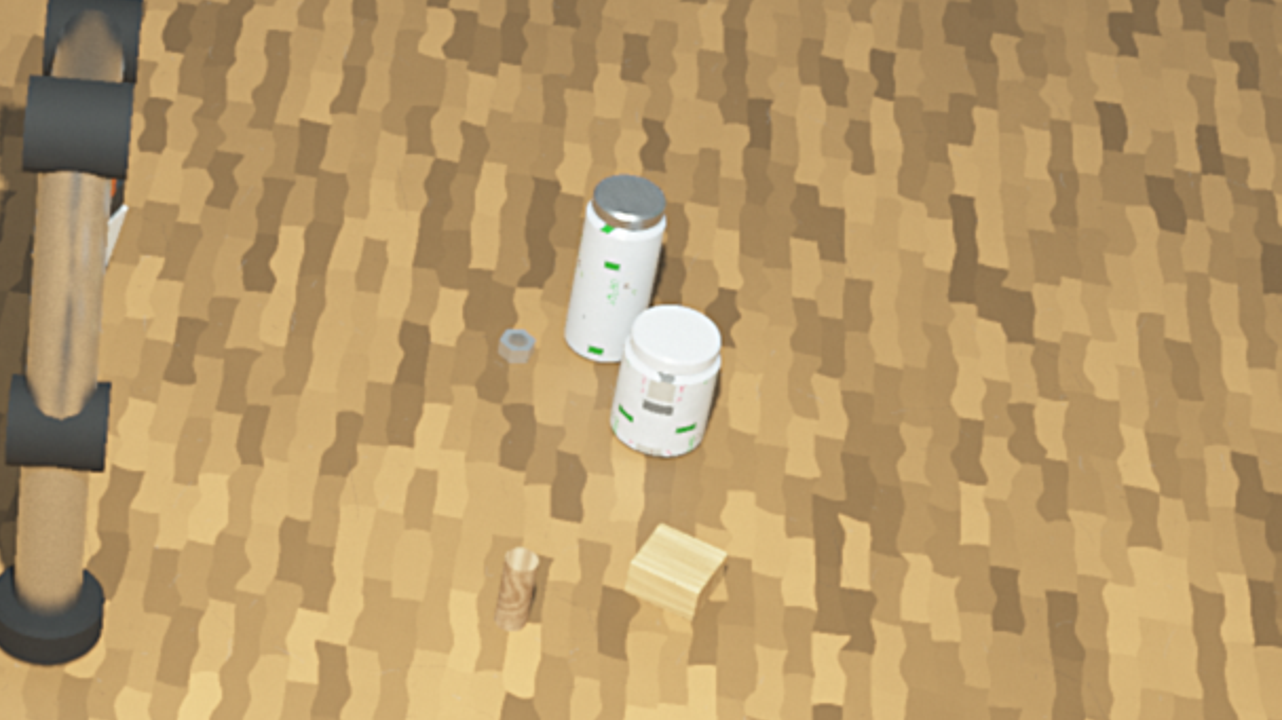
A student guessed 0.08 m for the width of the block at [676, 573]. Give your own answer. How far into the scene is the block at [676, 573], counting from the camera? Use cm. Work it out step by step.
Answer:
True size ≈ 6.2 cm
Edge pixels: (639, 555), (714, 589)
Apparent size = √((714 − 639)² + (589 − 555)²) = 82 px
Focal length ≈ 3540 px
Depth = focal length × true size ÷ apparent size = 3540 × 6.2 ÷ 82 = 267.7 cm
